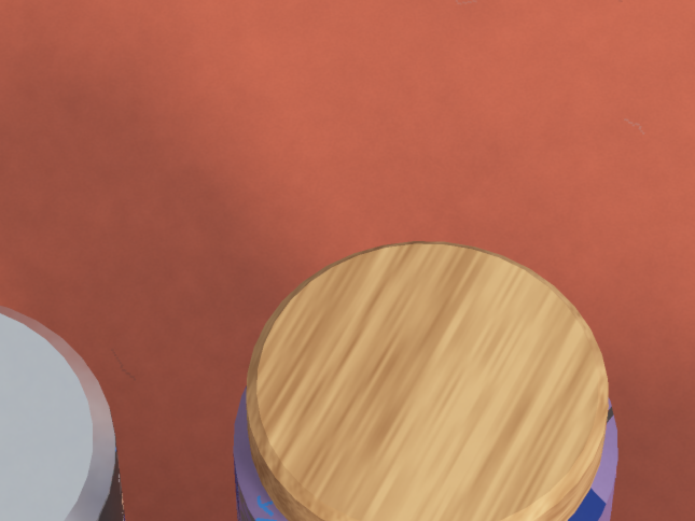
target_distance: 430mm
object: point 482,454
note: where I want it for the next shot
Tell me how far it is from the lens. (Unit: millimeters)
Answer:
601
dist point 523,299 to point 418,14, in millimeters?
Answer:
233
